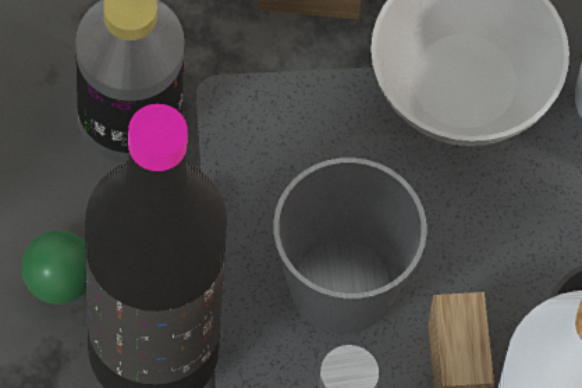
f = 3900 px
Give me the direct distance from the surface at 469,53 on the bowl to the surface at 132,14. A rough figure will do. 25 cm.
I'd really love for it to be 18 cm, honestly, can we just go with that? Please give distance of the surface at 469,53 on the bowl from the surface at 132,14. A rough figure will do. 25 cm.
